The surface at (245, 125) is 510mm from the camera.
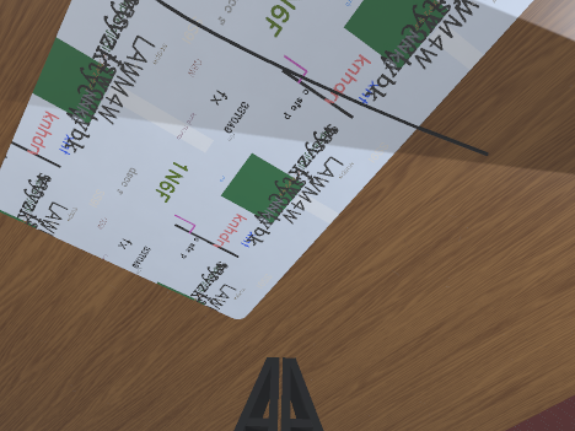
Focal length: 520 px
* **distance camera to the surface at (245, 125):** 510mm
